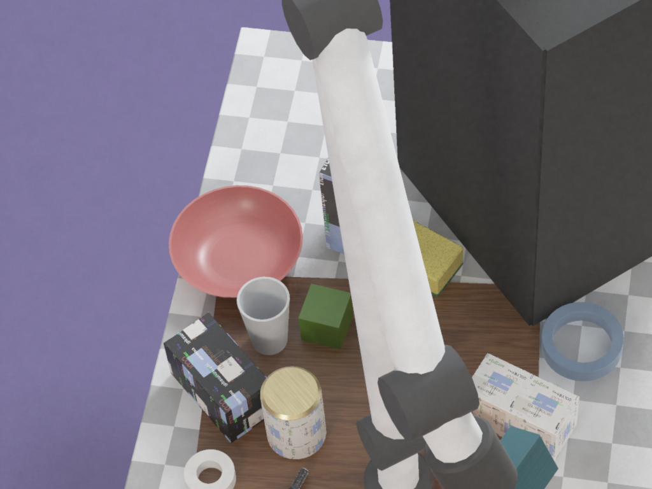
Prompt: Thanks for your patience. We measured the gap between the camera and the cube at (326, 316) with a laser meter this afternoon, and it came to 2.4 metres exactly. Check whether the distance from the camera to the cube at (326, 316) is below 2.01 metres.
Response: no

